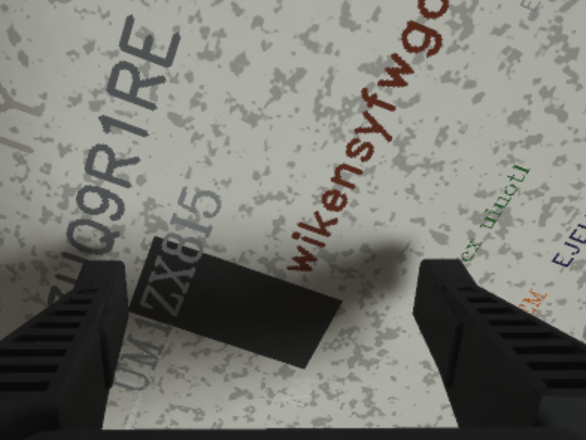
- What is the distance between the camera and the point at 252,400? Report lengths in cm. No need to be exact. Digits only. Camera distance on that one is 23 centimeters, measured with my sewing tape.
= 23
